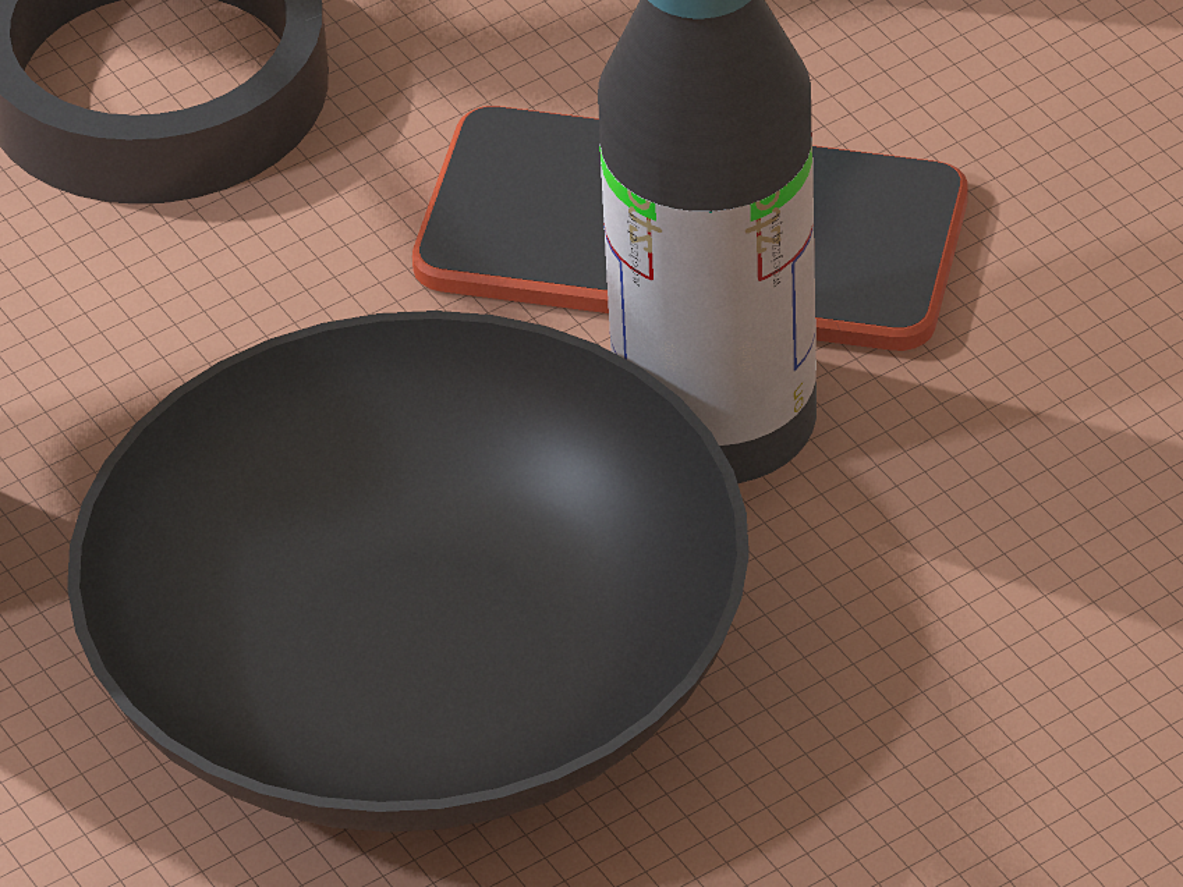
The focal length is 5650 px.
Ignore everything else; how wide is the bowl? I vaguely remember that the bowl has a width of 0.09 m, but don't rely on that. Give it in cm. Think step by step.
Depth: about 138.2 cm
Edge pixels: (67, 588), (749, 554)
Size in the image = sqrt((749 - 67)^2 + (588 - 554)^2) = 683 px
Real size = depth * size in the image / focal length = 138.2 * 683 / 5650 = 16.7 cm
